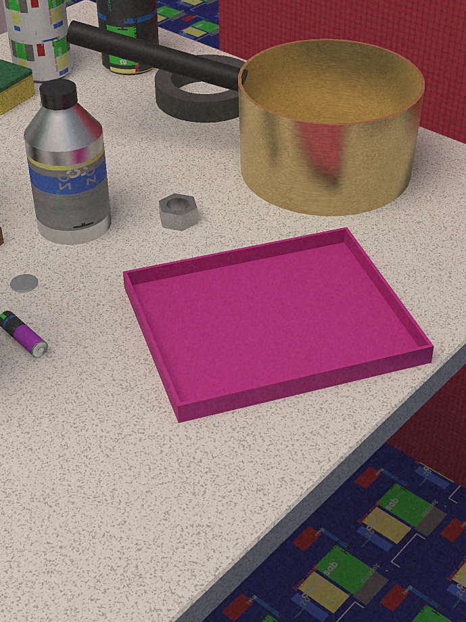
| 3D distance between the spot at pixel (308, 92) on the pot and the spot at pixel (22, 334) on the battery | 16.3 inches. |
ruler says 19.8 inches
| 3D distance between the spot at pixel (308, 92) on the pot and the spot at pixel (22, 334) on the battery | 19.8 inches. |
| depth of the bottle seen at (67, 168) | 40.3 inches. |
